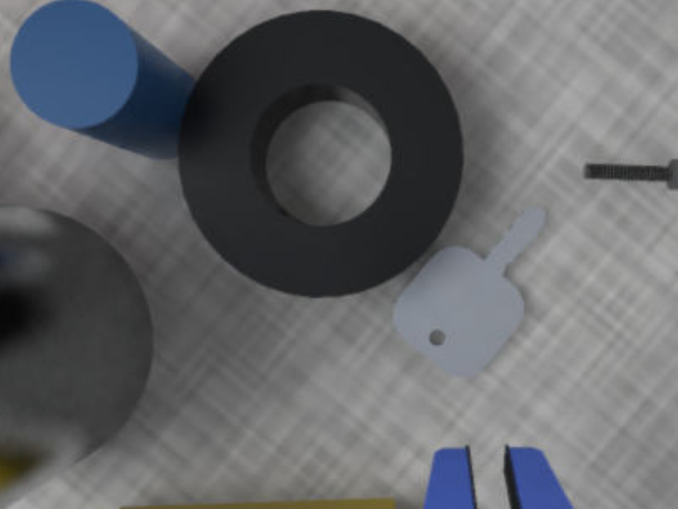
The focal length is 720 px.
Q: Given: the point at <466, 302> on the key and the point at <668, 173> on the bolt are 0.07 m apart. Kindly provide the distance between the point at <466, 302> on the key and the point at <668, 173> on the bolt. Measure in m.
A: 0.07
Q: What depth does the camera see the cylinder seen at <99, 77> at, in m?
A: 0.17
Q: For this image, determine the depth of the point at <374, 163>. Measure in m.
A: 0.22
